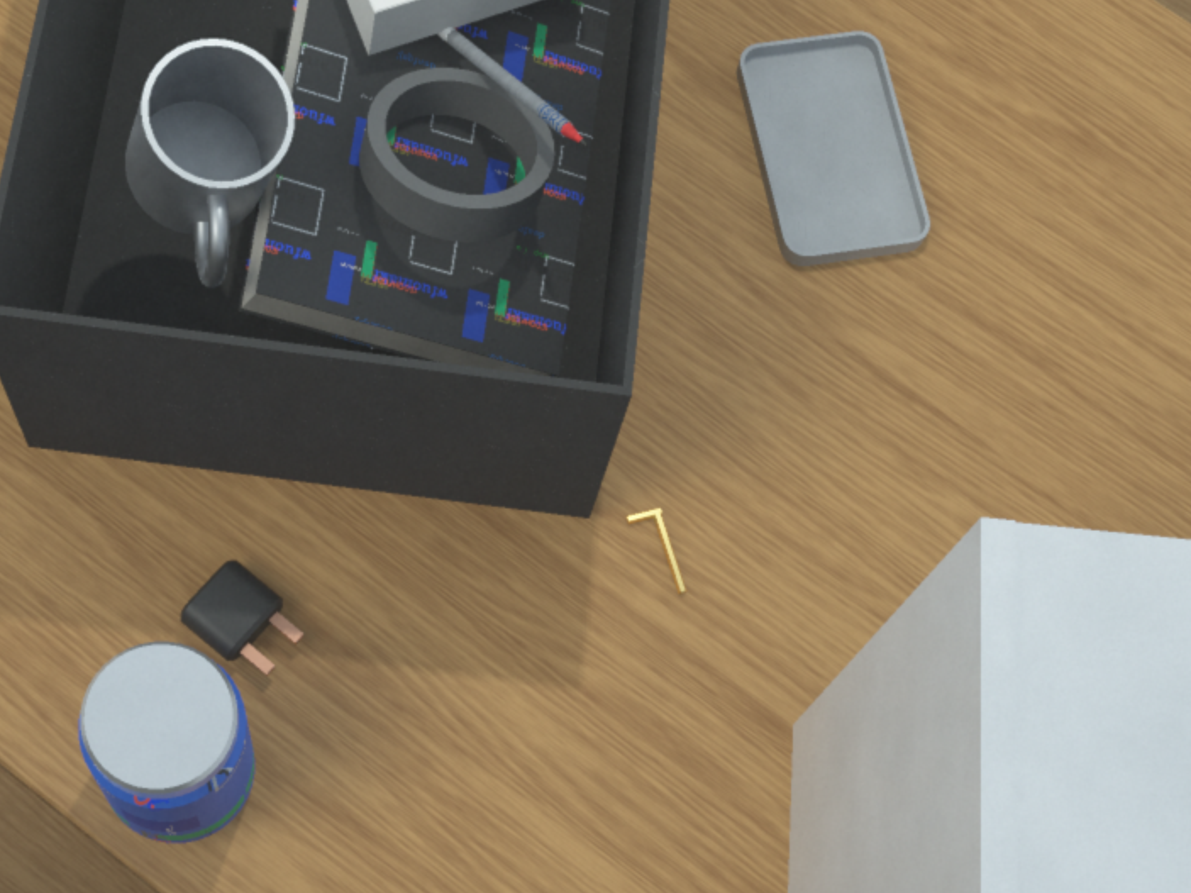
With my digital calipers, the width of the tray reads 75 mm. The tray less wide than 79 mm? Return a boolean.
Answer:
True
